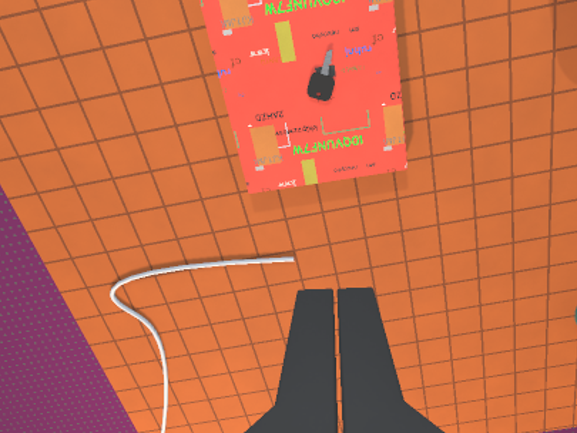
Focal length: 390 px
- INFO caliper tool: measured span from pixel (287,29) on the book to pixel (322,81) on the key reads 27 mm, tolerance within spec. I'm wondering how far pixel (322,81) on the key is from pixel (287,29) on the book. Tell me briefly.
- According to the information above, 27 mm.
